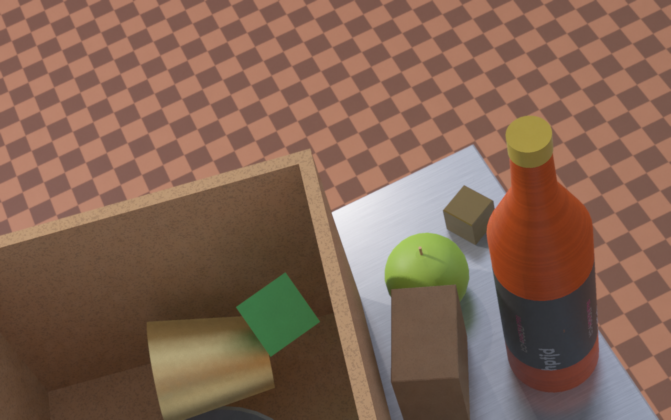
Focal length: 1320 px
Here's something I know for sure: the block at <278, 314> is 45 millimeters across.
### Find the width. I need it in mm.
45 millimeters

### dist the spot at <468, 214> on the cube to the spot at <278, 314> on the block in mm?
approx. 236 millimeters

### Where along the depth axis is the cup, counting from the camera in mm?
approx. 1020 millimeters

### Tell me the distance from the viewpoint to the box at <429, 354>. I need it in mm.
approx. 1015 millimeters

